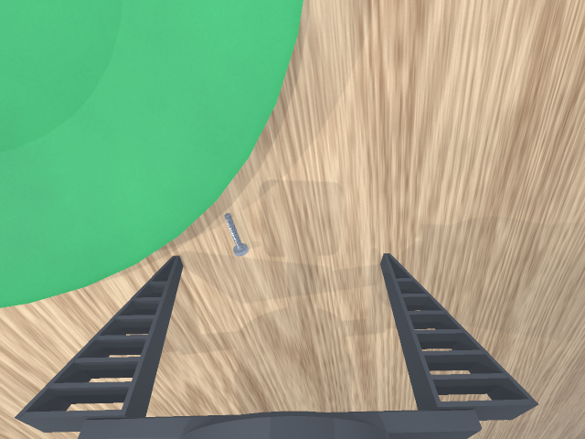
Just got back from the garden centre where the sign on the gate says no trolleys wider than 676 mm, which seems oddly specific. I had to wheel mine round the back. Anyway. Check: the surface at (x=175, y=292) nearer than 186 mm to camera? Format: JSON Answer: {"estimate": true}
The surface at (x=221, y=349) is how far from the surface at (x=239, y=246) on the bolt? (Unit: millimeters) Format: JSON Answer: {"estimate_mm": 82}
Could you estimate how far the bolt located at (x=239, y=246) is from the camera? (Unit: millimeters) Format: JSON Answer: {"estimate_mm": 151}
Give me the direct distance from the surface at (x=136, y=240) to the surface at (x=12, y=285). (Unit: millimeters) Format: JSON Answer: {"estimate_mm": 46}
